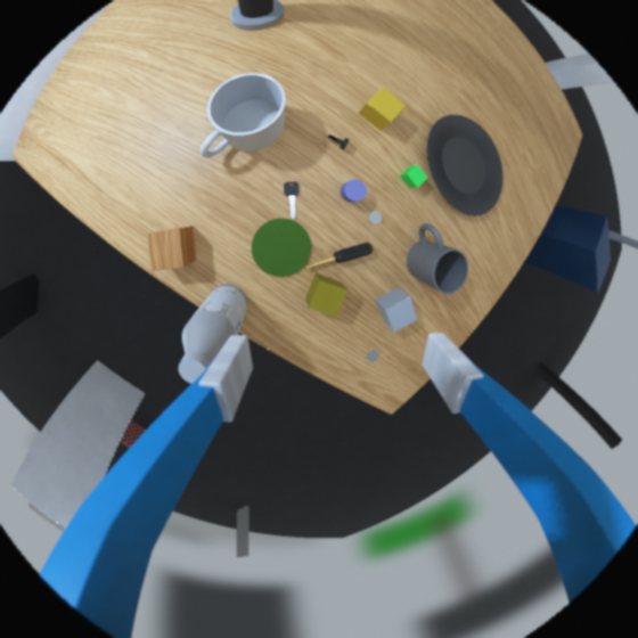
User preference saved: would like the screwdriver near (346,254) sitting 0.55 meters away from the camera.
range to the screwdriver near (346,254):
0.334 meters
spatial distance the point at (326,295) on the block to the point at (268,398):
1.356 meters
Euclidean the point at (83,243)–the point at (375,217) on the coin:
1.641 meters
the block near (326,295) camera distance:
0.331 meters
